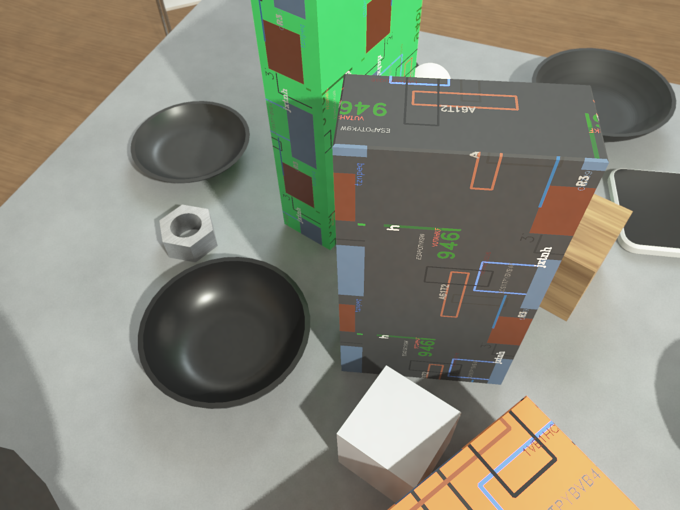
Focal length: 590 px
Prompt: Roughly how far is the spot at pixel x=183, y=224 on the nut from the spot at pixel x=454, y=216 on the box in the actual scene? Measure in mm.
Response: Around 228 mm, point to point.

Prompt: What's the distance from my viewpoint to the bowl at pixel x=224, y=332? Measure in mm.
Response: Close to 345 mm.

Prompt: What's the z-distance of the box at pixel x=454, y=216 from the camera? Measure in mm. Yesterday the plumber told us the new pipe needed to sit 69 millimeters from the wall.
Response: I'd estimate 217 mm.

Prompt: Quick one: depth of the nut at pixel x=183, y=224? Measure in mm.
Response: 391 mm or so.

